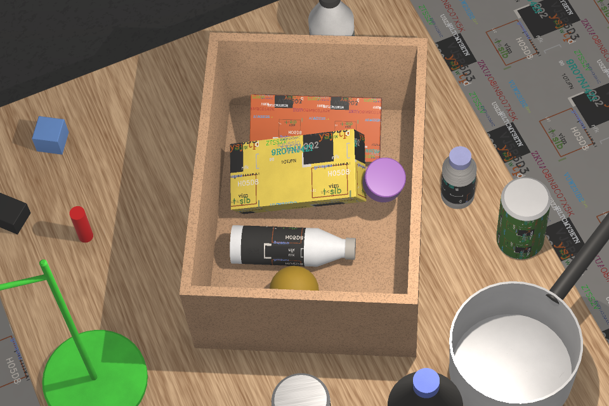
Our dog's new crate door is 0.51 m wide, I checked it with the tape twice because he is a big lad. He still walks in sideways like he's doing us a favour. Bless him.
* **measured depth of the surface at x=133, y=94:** 2.33 m
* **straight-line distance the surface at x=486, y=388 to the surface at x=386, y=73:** 0.46 m
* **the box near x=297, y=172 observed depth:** 2.15 m
